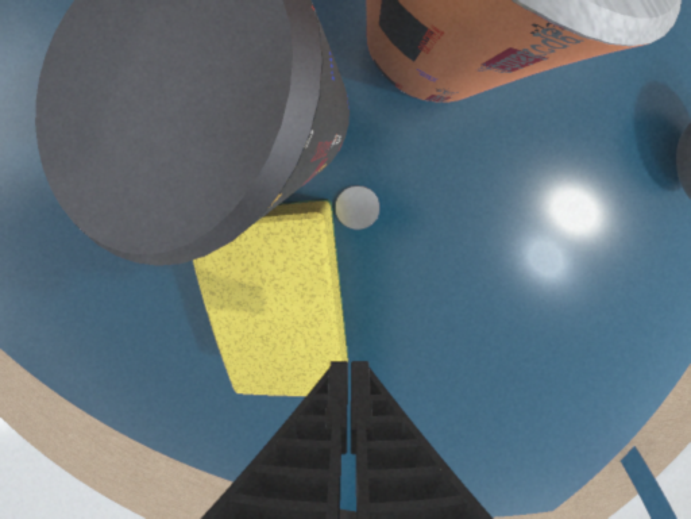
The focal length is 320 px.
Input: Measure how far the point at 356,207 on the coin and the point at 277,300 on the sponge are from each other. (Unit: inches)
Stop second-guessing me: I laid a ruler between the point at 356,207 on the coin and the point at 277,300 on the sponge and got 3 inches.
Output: 3 inches
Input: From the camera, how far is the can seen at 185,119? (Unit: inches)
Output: 2.3 inches
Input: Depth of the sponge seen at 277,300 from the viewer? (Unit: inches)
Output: 7.2 inches
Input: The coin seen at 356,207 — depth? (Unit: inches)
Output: 8 inches
